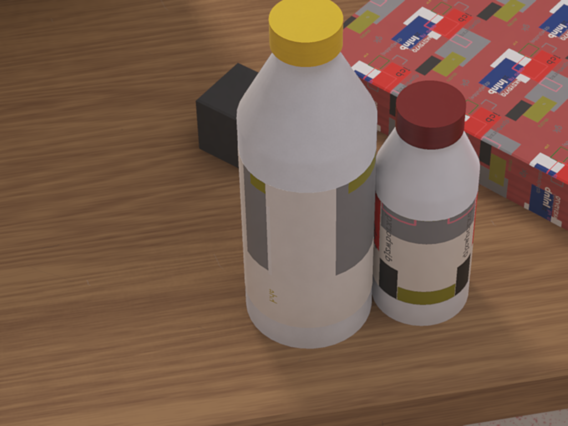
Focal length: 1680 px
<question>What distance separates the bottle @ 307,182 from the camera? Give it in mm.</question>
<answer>700 mm from the camera.</answer>
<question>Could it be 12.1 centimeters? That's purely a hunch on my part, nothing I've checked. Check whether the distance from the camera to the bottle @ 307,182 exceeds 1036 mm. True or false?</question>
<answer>false</answer>
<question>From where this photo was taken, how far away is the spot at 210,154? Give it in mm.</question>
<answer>It's 870 mm away.</answer>
